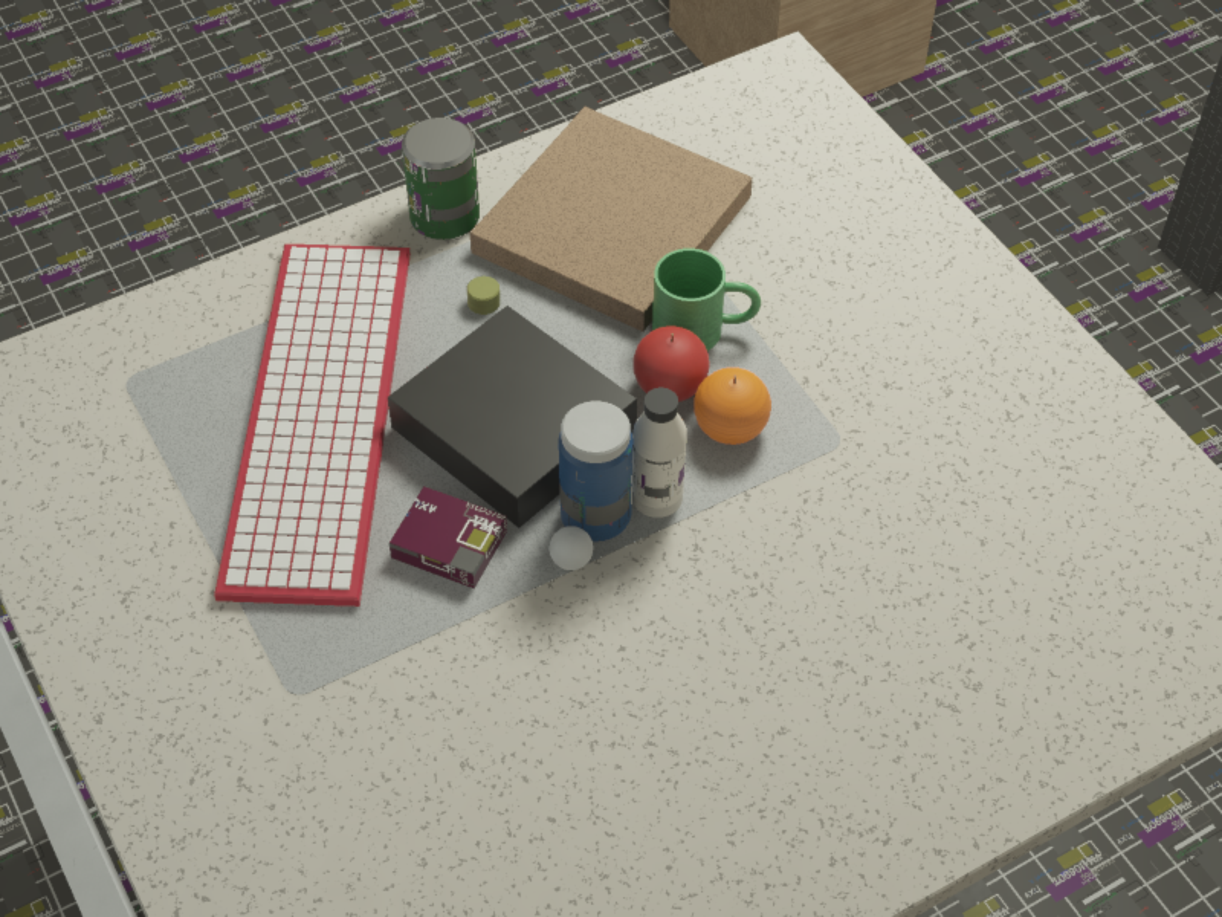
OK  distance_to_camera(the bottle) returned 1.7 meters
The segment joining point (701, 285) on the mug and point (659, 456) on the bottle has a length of 0.27 meters.
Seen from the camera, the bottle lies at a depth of 1.7 meters.
